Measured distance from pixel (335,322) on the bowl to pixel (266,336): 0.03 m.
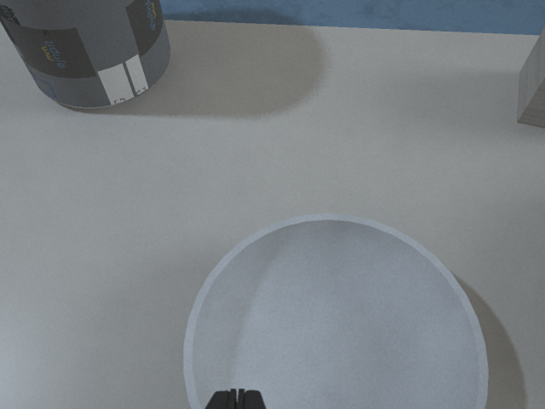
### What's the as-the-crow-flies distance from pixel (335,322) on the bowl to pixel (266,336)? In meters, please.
0.03 m

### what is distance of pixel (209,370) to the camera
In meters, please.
0.194 m

